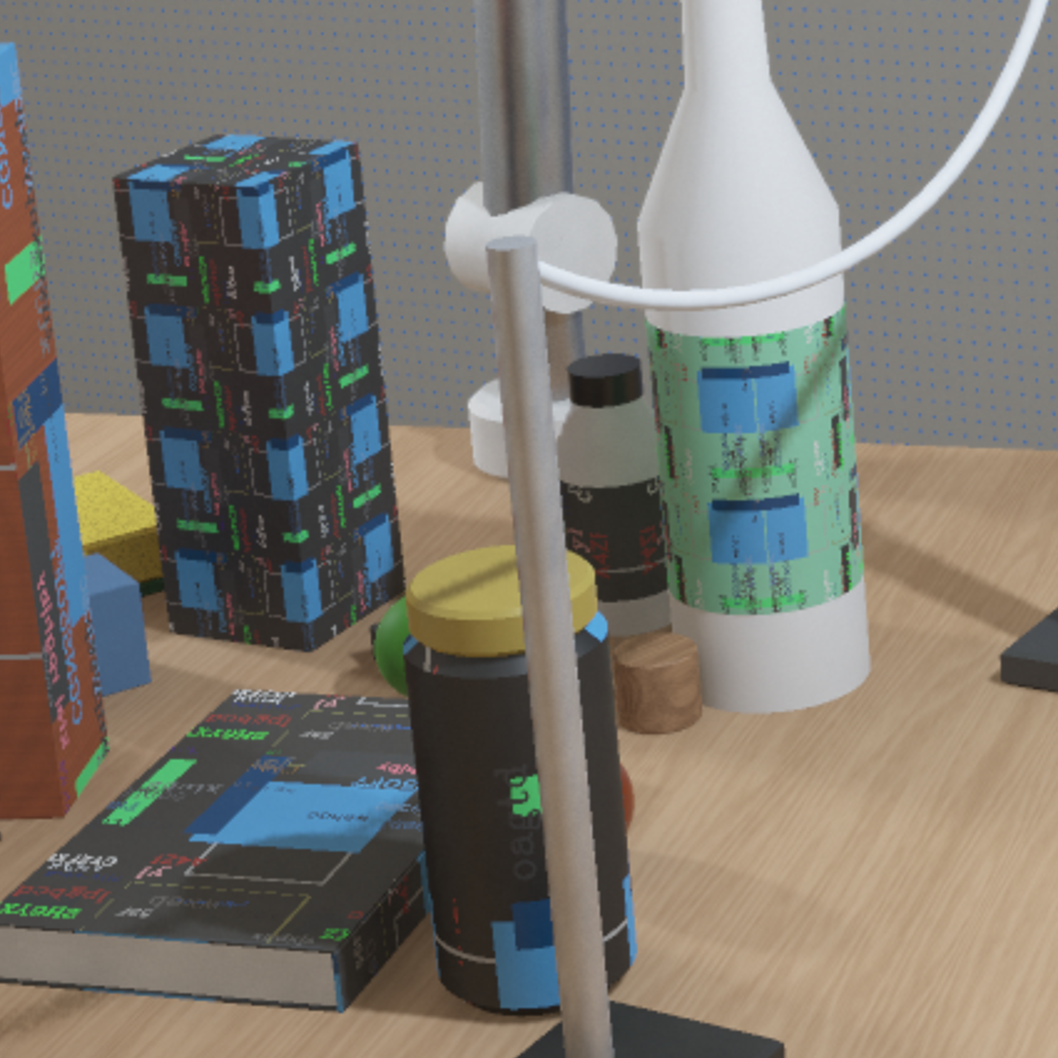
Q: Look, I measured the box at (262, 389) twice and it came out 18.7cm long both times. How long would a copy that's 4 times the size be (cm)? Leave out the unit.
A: 74.8
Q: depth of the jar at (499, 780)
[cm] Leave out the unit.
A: 88.8
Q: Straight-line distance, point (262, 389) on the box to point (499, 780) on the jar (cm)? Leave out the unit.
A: 30.5
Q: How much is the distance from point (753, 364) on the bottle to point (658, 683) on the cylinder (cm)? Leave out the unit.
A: 11.3
